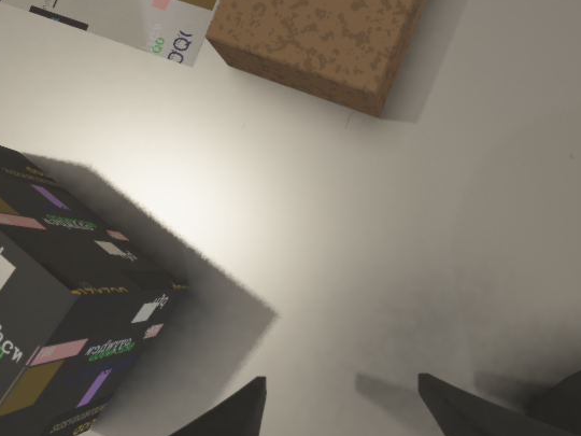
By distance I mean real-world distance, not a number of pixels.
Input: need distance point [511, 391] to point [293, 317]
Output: around 0.082 meters
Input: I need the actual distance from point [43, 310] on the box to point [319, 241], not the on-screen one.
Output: around 0.1 meters
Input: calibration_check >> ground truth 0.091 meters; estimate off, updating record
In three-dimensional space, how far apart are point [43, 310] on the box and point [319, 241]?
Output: 0.091 meters
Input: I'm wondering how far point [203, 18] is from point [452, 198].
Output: around 0.117 meters
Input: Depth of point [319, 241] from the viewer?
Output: around 0.184 meters
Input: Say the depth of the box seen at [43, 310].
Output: around 0.127 meters
